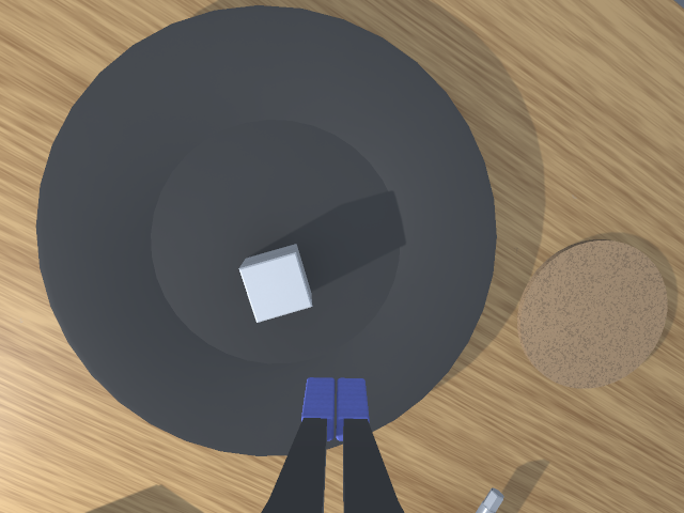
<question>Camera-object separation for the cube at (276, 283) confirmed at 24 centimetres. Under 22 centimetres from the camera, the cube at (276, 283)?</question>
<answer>Nope.</answer>
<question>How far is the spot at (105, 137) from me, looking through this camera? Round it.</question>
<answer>24 centimetres.</answer>
